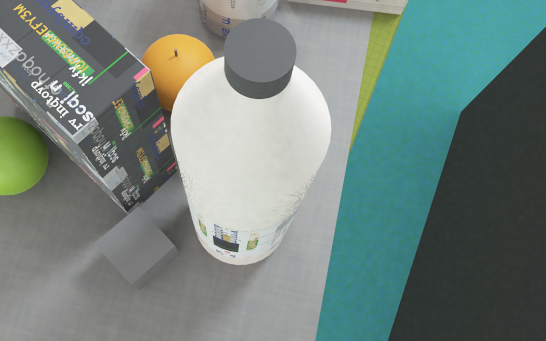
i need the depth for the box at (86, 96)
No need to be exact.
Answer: approx. 33 cm
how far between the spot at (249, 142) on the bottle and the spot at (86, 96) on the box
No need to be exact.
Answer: approx. 13 cm
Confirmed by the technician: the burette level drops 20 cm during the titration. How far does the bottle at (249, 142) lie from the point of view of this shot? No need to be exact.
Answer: approx. 26 cm
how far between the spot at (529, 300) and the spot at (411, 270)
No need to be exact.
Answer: approx. 60 cm
